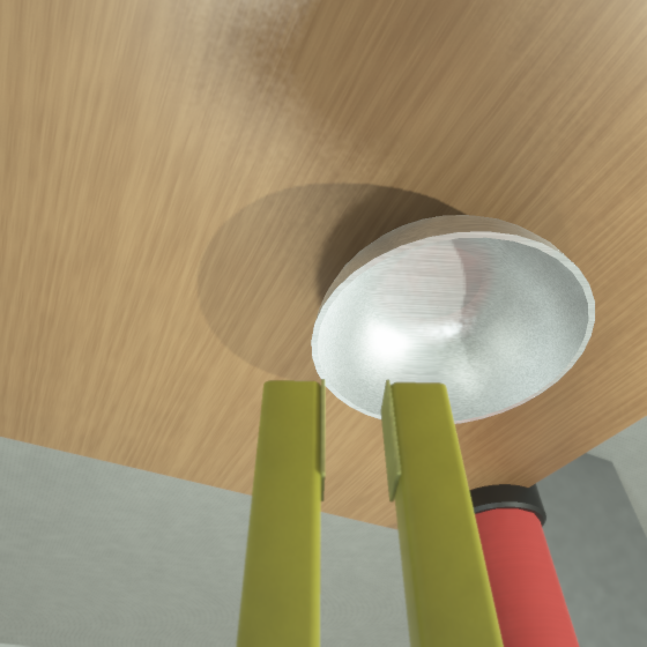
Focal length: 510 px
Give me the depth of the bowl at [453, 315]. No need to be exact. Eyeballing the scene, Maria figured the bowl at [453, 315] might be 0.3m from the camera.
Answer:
0.31m.
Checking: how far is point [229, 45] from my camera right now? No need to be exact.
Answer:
0.21m.
